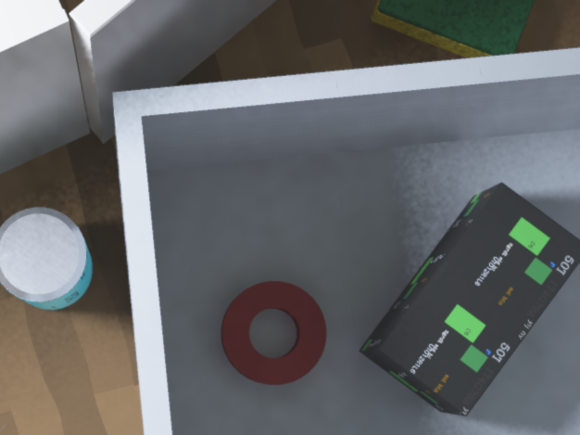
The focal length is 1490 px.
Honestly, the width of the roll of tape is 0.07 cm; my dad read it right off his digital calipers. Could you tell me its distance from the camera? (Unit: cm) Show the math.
0.07 cm can't be right, so I'll go by the picture.
Actual size ≈ 6.5 cm
Opposite edges: (237, 296), (310, 370)
Apparent size = sqrt((310 - 237)^2 + (370 - 296)^2) = 104 px
Distance = focal length * actual size / apparent size = 1490 * 6.5 / 104 = 93.1 cm
